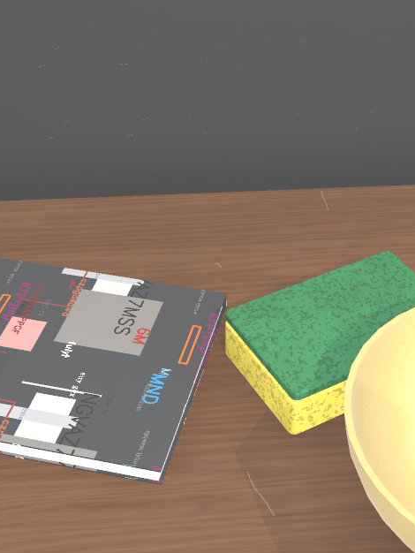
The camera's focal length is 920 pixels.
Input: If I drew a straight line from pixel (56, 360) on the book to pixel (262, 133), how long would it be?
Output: ~23.2 centimeters
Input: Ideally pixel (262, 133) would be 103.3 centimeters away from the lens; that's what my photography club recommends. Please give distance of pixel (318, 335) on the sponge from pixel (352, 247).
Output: ~12.4 centimeters
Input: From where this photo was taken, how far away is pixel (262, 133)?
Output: ~63.4 centimeters
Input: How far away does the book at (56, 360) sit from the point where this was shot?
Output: ~49.5 centimeters
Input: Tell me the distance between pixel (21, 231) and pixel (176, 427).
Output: ~20.6 centimeters
